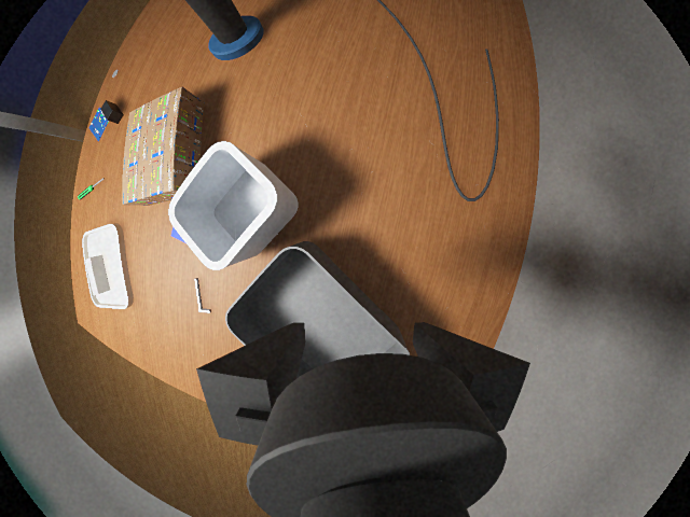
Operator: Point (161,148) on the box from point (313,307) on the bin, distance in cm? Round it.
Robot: 29
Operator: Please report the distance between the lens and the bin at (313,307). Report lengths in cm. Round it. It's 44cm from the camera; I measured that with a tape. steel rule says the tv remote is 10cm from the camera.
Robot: 44
